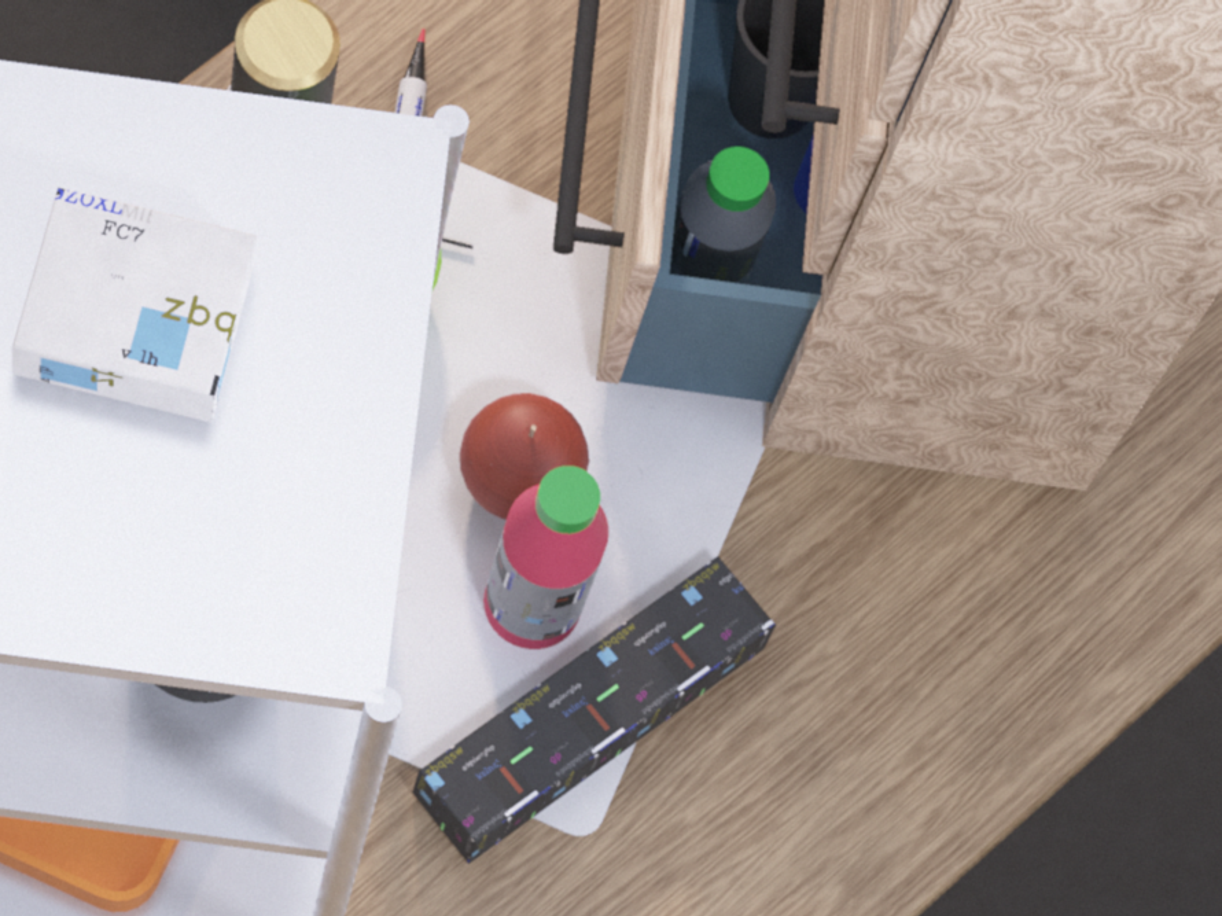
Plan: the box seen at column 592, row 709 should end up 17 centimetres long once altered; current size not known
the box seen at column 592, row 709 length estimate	20 centimetres
